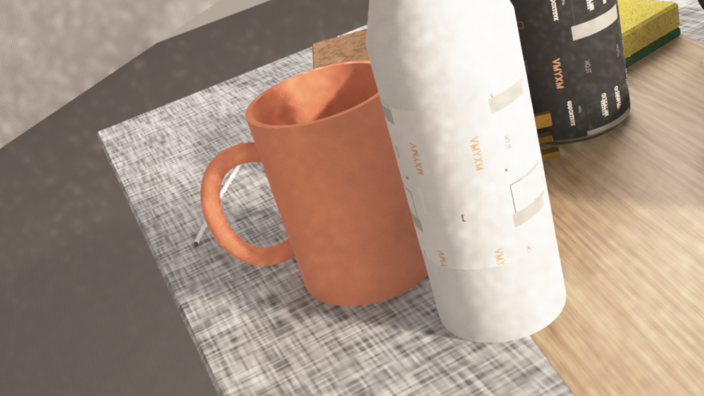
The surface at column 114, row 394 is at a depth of 1.971 metres.
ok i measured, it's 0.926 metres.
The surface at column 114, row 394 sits 0.926 metres from the camera.
